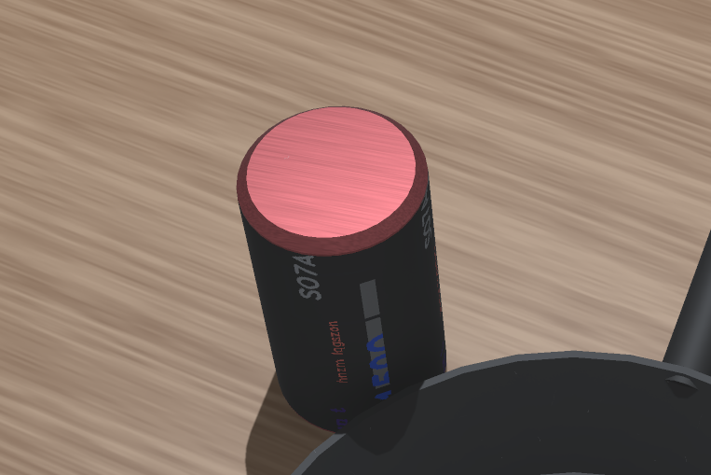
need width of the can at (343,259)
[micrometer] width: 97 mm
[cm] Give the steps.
True size = 9.7 cm (as stated)
Answer: 9.7 cm
